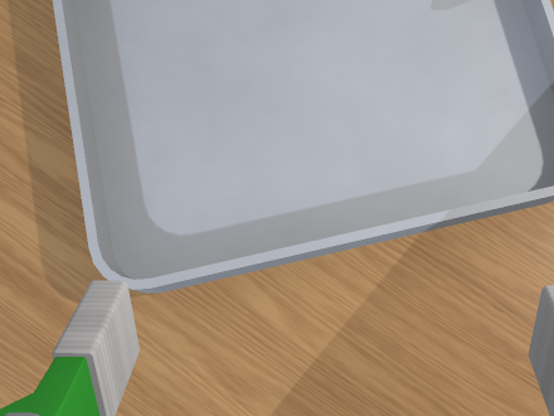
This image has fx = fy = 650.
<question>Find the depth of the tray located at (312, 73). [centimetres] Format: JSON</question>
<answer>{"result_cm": 34}</answer>
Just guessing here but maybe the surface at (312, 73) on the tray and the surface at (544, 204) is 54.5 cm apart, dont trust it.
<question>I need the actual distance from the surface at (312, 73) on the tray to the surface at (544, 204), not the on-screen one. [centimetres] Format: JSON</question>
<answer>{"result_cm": 13.8}</answer>
